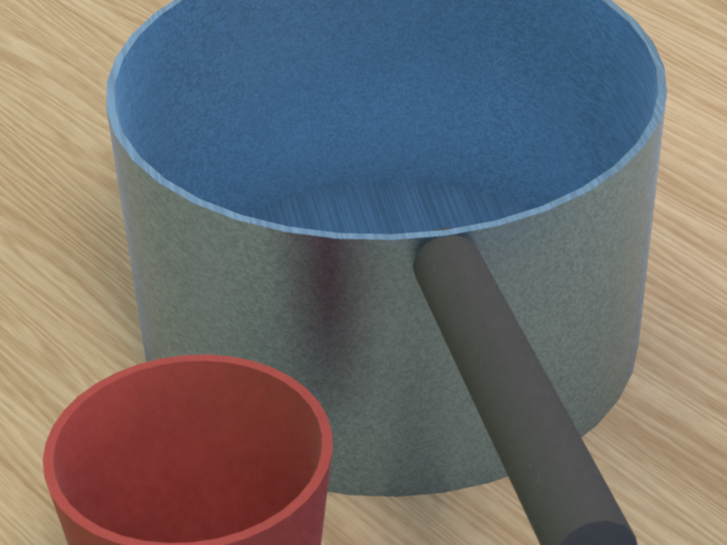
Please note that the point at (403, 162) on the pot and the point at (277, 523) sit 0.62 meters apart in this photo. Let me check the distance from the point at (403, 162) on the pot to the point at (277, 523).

I get 0.62 meters.

